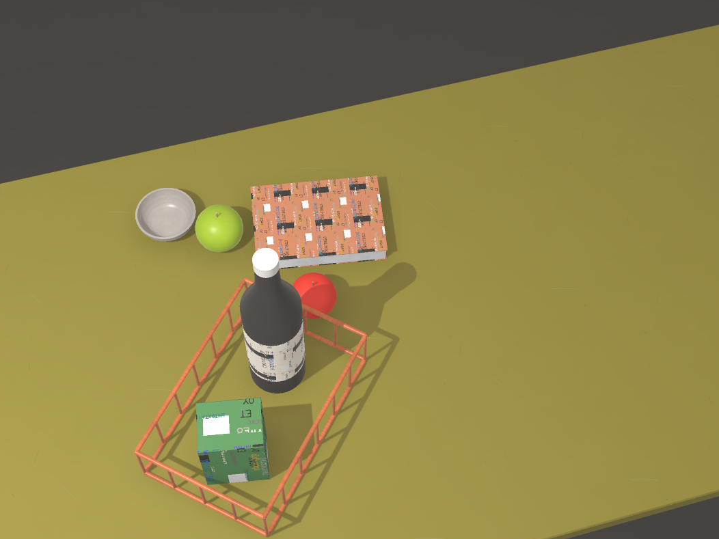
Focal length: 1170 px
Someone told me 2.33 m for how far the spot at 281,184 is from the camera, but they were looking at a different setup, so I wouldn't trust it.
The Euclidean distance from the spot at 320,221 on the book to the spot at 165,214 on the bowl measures 0.23 m.
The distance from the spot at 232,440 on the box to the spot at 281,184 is 0.44 m.
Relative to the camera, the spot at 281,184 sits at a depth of 1.7 m.
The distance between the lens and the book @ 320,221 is 1.67 m.
